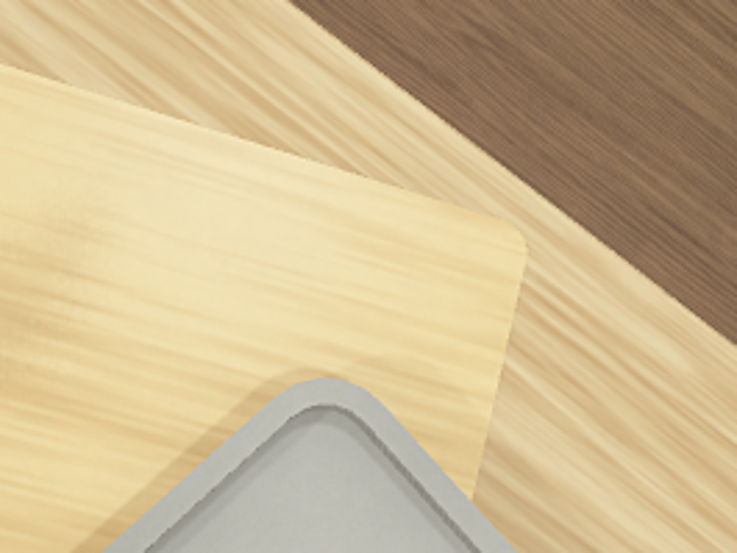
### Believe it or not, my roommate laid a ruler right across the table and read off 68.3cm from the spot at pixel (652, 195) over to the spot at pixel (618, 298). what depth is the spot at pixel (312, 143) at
36cm from the camera.

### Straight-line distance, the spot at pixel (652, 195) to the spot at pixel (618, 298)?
It comes to 68.3cm.

